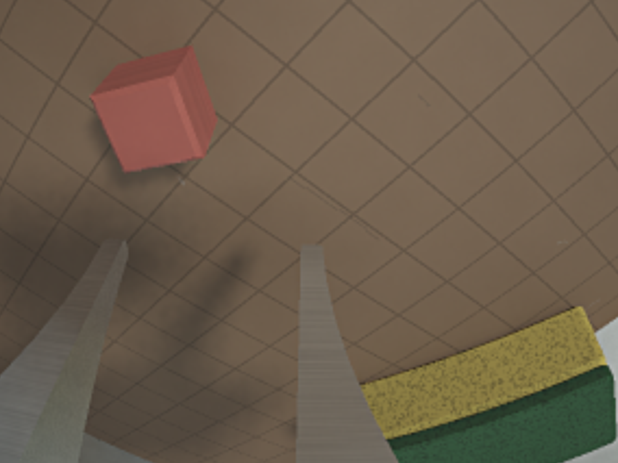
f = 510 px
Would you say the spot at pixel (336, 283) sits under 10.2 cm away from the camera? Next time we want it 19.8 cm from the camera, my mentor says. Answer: No
